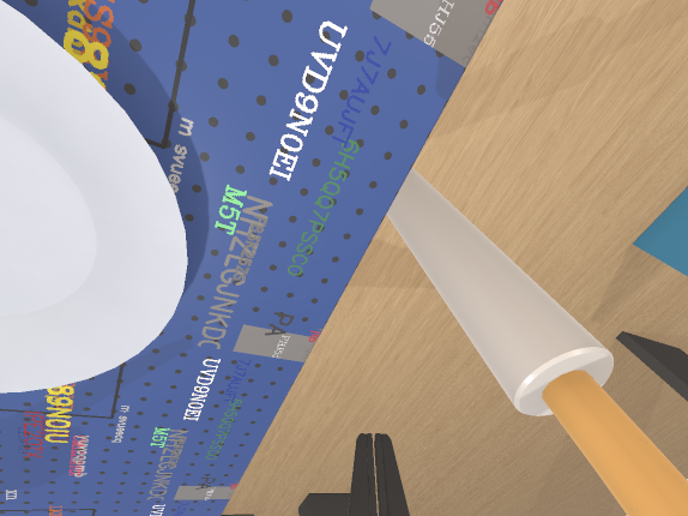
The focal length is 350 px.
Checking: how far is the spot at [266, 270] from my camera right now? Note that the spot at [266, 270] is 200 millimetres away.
The depth is 200 millimetres.
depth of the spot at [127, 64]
136 millimetres.
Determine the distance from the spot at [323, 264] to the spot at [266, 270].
Straight line: 33 millimetres.
